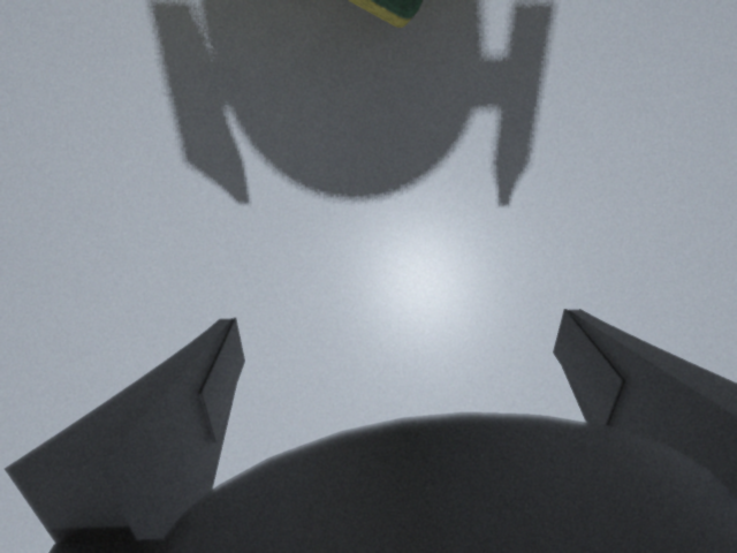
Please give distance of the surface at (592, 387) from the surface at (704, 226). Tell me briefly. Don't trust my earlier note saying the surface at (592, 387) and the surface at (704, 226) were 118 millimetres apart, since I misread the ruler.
roughly 100 millimetres

